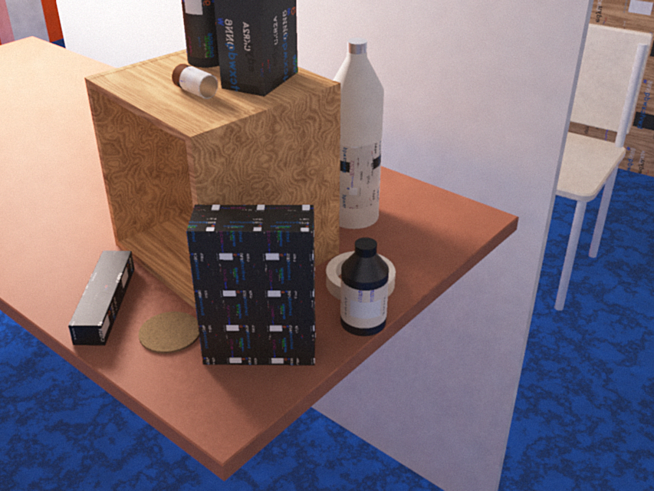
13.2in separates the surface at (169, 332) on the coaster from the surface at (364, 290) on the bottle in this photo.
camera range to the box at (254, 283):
43.1in
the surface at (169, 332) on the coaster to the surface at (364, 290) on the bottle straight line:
13.2in
